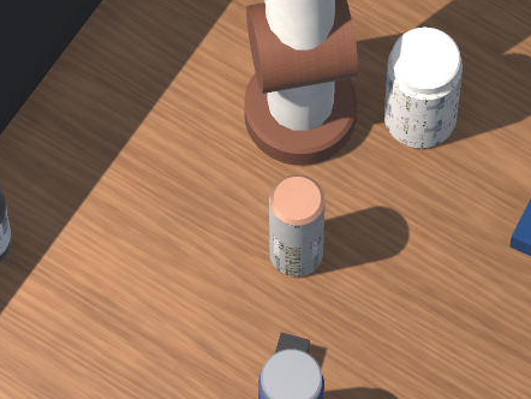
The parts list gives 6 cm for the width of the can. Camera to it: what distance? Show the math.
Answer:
Real size ~ 6.0 cm (given)
Opposite edges: (269, 225), (323, 225)
Size in the image = 323 - 269 = 54 px
Focal length ~ 3330 px
Distance from the camera = focal length * real size / size in the image = 3330 * 6.0 / 54 = 370.0 cm
